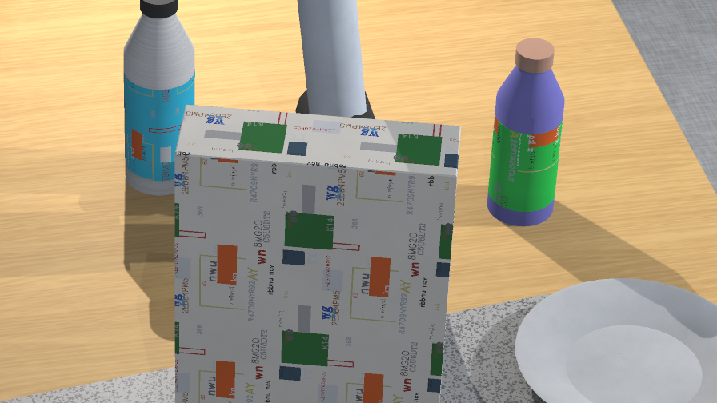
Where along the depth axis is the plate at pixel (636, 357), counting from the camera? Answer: 2.09 m.
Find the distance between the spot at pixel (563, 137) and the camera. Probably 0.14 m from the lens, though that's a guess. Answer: 2.32 m.
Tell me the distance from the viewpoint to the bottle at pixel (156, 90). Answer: 2.17 m.
